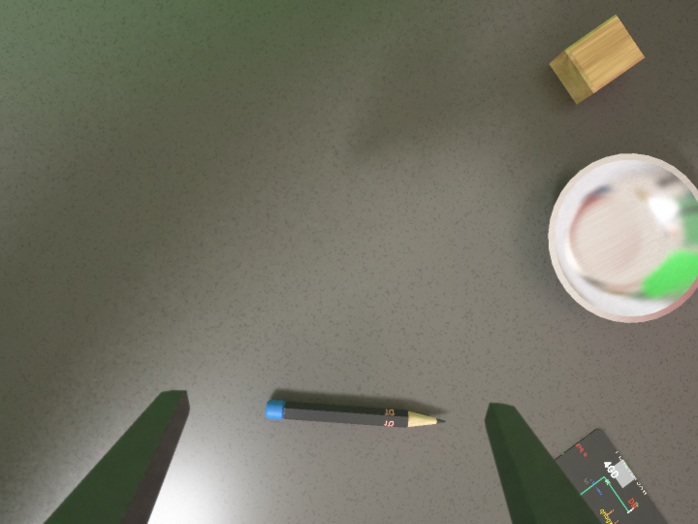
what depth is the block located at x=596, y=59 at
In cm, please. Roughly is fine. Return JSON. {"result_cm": 21}
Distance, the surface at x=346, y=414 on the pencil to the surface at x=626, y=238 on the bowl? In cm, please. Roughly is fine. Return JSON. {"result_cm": 17}
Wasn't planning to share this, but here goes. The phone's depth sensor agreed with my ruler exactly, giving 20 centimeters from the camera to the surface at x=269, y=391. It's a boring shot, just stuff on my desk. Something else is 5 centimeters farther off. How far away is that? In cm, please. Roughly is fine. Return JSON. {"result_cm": 25}
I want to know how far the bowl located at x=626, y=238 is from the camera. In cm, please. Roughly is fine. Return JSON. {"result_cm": 20}
